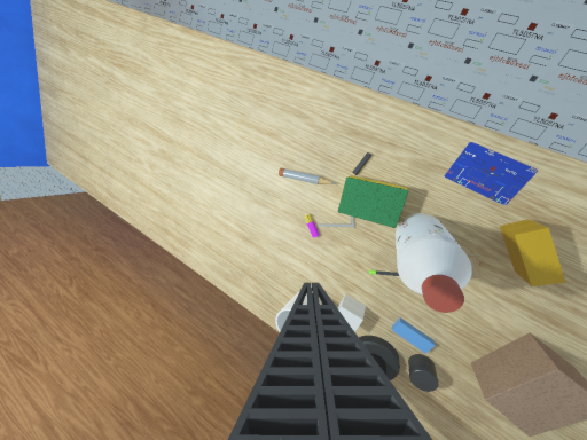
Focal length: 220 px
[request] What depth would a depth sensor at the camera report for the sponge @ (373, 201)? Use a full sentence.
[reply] The distance from the camera to the sponge @ (373, 201) is 32.6 cm.
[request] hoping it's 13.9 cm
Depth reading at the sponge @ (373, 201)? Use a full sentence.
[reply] Measured from the camera, the sponge @ (373, 201) is 32.6 cm away.
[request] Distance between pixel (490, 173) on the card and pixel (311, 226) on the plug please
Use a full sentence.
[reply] The vector from pixel (490, 173) on the card to pixel (311, 226) on the plug has a length of 27.2 cm.
